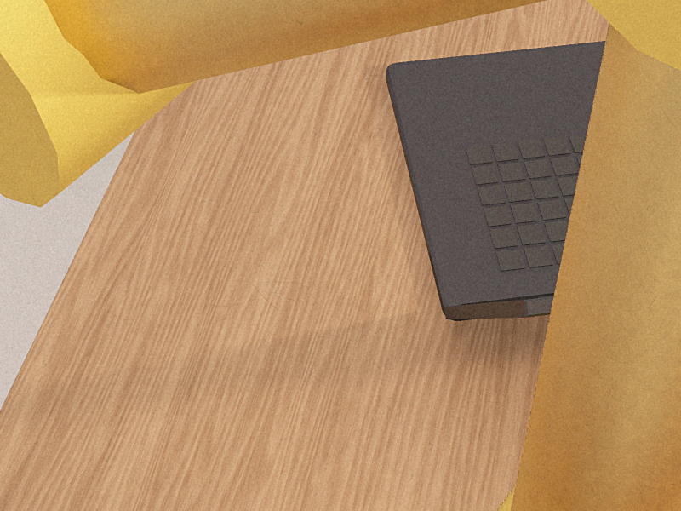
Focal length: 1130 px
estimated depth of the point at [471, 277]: 0.74 m
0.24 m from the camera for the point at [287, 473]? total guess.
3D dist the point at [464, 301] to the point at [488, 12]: 0.48 m
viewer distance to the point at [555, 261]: 0.75 m
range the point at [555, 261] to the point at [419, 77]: 0.19 m
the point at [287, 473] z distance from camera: 0.67 m
